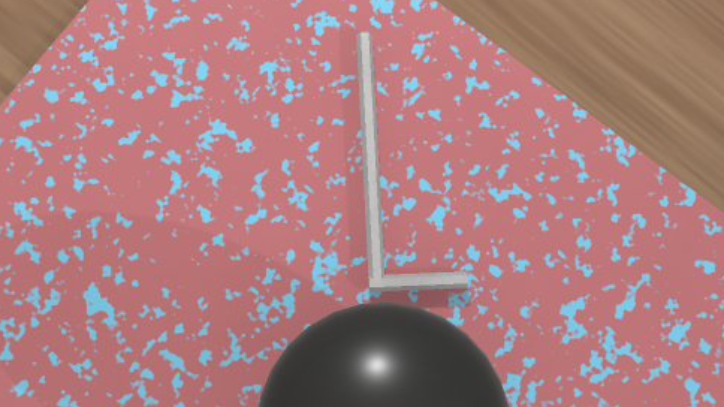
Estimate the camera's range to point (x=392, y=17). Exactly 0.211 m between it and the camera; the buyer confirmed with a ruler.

0.211 m

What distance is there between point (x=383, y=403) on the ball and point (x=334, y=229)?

0.06 m

